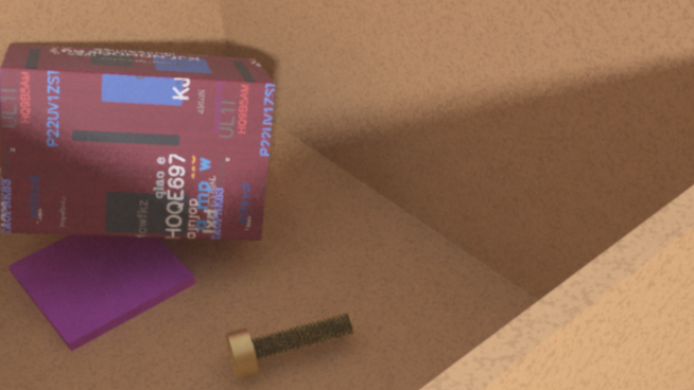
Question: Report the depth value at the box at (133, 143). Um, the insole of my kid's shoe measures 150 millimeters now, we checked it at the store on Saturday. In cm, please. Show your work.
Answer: Real size ≈ 12.9 cm
Edge pixels: (0, 137), (268, 147)
Size in pixels = √((268 − 0)² + (147 − 137)²) = 268 px
Focal length ≈ 1100 px
Depth = focal length × real size / size in pixels = 1100 × 12.9 / 268 = 52.9 cm
